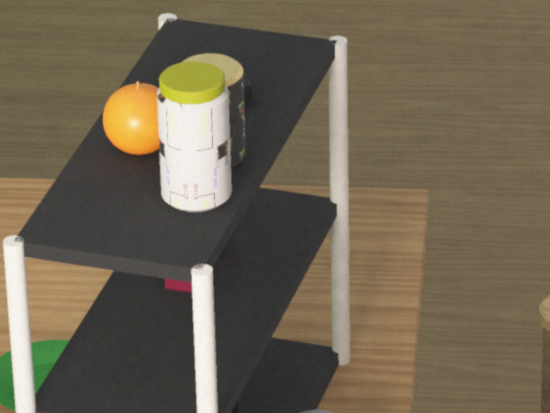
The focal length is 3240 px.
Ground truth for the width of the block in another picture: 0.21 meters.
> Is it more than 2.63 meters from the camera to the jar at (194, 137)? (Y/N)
Y
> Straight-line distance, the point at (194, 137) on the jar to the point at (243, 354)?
0.32 meters
